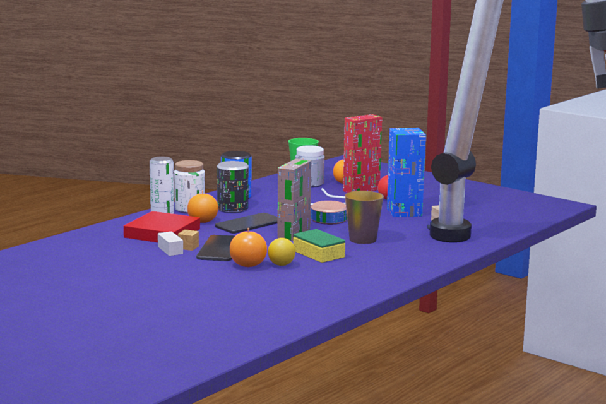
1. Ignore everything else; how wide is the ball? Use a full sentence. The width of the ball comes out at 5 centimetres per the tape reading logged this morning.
The ball measures 5 centimetres across.
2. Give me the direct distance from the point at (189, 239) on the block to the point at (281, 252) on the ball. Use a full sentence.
The Euclidean distance from the point at (189, 239) on the block to the point at (281, 252) on the ball measures 21 centimetres.
